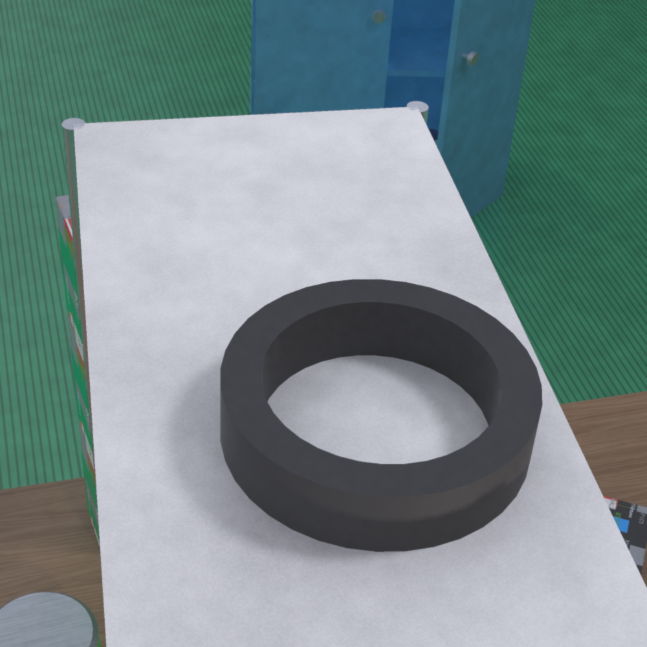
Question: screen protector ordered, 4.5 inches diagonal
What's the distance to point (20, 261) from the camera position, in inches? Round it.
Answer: Maybe 98 inches.

